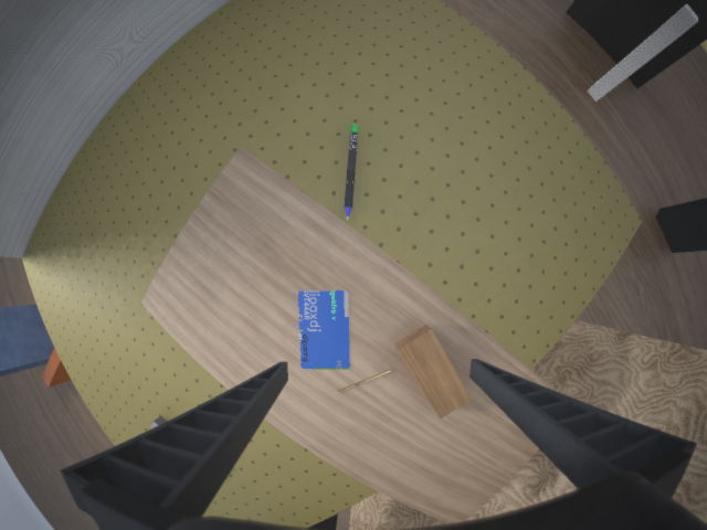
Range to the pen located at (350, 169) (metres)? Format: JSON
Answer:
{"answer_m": 0.31}
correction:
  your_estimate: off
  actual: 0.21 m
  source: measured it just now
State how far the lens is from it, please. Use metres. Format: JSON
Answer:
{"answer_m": 0.21}
